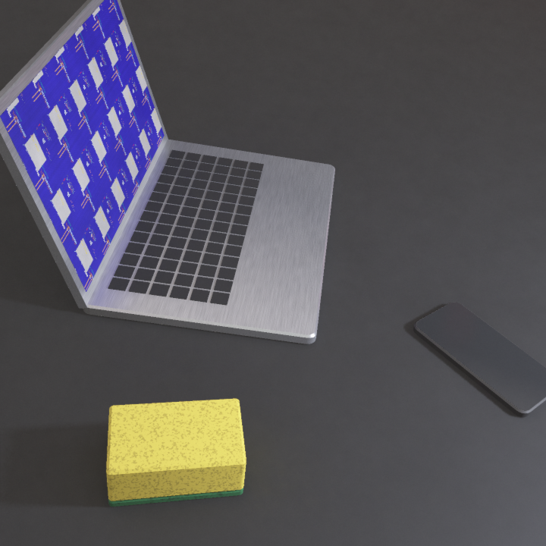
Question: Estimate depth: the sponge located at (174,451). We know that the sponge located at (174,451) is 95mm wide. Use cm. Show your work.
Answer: Physical size ≈ 9.5 cm, as given
Endpoints: (107, 456), (244, 445)
Size in the image = √((244 − 107)² + (456 − 445)²) = 137 px
Focal length ≈ 750 px
Depth = focal length × physical size / size in the image = 750 × 9.5 / 137 = 52.0 cm
